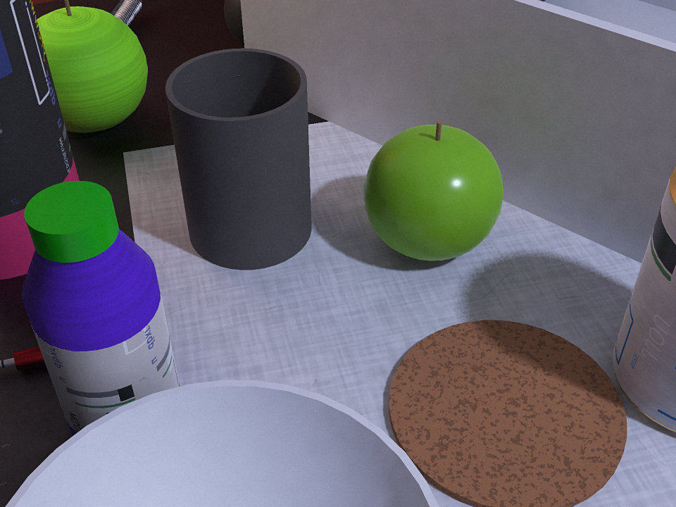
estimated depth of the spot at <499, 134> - 46 cm.
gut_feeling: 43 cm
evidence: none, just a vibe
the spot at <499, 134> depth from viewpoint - 46 cm.
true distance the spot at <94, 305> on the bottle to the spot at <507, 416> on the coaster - 18.3 cm.
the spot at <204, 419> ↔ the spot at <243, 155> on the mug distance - 12.9 cm.
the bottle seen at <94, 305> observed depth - 29.5 cm.
